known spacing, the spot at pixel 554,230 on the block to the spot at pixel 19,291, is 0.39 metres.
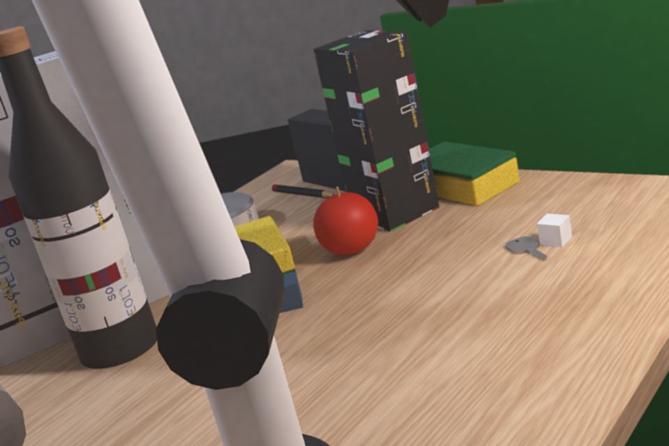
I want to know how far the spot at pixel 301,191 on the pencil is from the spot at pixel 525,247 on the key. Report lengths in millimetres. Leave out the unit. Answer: 269
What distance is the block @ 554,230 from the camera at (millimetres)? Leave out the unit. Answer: 617
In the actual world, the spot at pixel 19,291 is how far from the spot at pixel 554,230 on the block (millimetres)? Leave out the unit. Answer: 390
